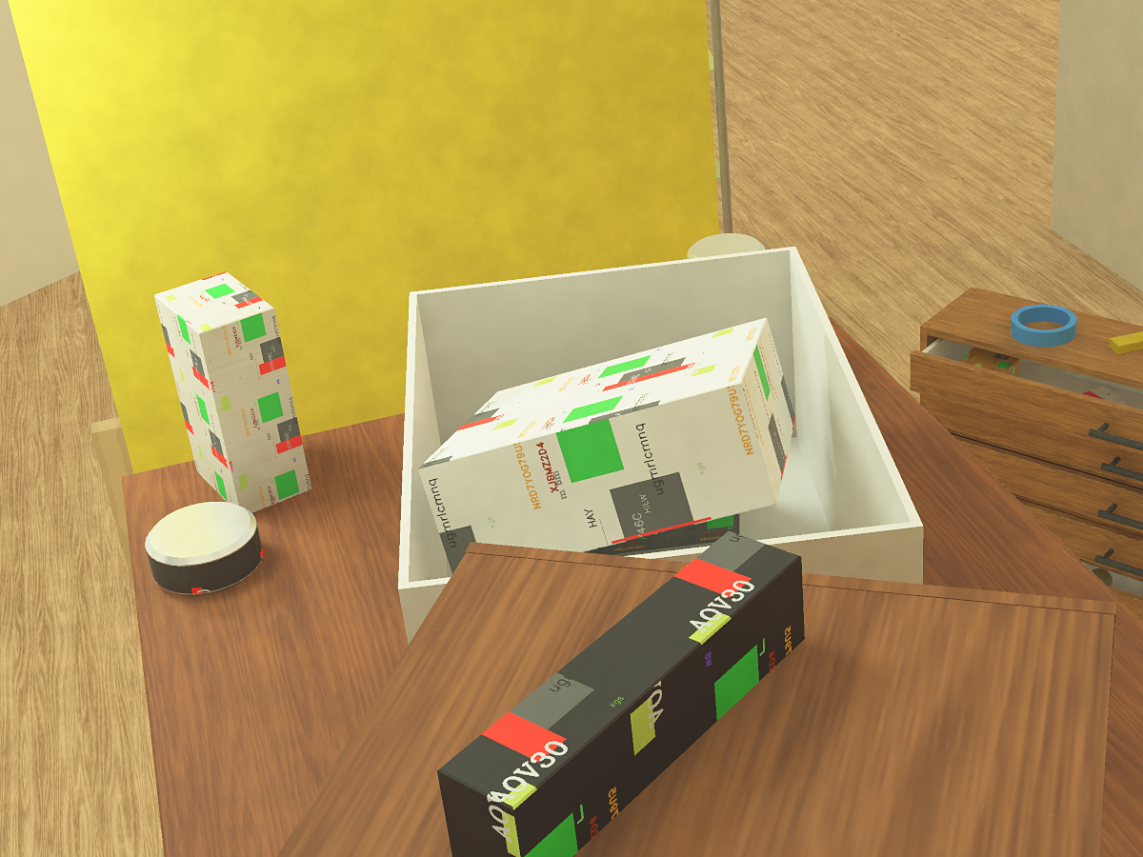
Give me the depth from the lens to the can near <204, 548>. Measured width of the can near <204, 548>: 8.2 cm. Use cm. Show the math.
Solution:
True span: about 8.2 cm, as given
Edge pixels: (150, 562), (258, 535)
Apparent span = sqrt((258 - 150)^2 + (562 - 535)^2) = 111 px
Focal length: about 1700 px
Distance = focal length * true span / apparent span = 1700 * 8.2 / 111 = 125.6 cm
